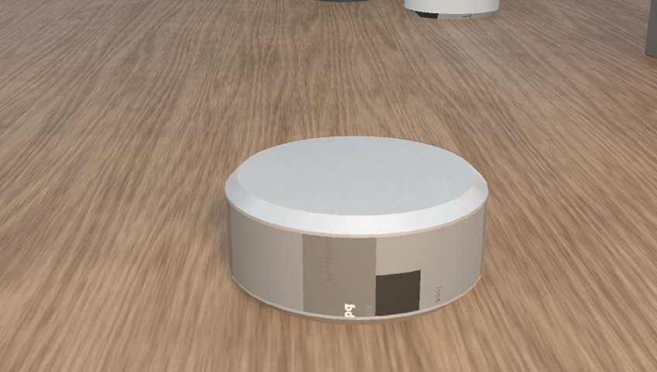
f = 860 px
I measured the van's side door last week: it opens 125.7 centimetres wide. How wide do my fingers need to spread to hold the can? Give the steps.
Distance from the camera: about 26.9 cm
Endpoints: (227, 230), (485, 230)
Size in pixels = 485 - 227 = 258 px
Actual size = distance from the camera * size in pixels / focal length = 26.9 * 258 / 860 = 8.1 cm
